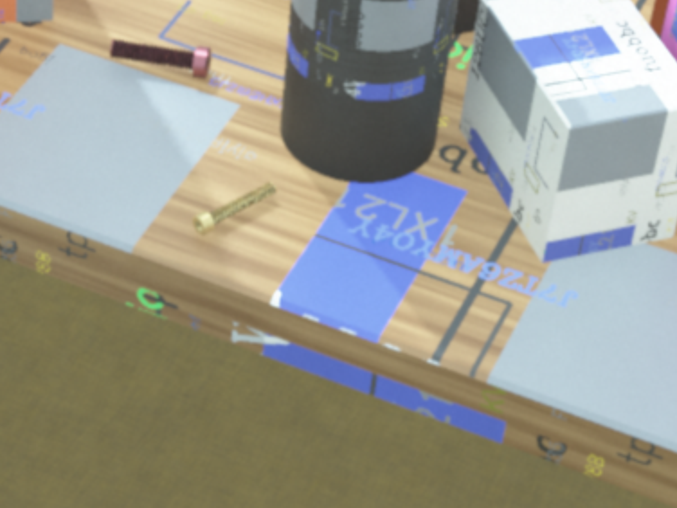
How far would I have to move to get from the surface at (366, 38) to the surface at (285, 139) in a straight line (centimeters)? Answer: 7.1 cm
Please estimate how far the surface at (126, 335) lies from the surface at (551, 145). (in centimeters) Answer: 115.4 cm
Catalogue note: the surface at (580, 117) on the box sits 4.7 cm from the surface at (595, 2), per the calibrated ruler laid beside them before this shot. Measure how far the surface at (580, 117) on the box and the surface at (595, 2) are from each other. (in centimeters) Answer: 4.7 cm
